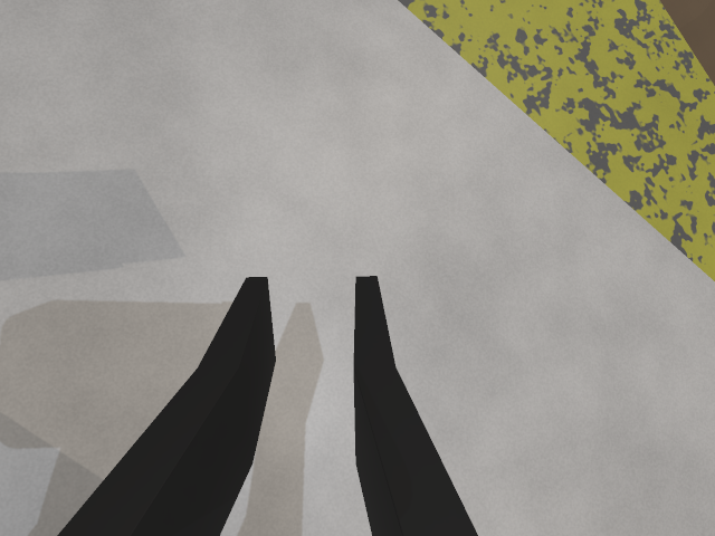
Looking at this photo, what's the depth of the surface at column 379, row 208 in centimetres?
16.7
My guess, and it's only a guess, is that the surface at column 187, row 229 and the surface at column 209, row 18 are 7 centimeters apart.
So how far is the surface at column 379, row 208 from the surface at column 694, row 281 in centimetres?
11.1
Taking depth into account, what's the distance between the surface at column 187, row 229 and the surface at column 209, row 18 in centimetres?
6.5
